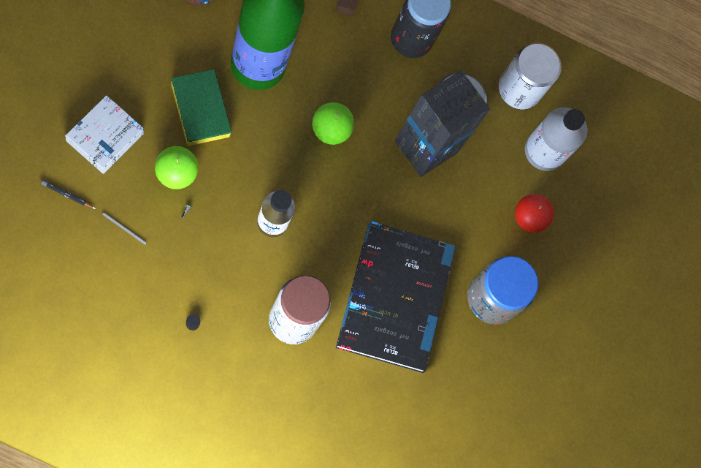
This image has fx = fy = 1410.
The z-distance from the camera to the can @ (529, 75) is 2.2 metres.
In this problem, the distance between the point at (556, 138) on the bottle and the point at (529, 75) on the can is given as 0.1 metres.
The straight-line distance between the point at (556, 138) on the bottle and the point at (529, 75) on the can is 0.1 metres.
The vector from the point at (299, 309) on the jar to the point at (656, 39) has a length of 1.5 metres.
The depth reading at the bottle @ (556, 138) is 2 metres.
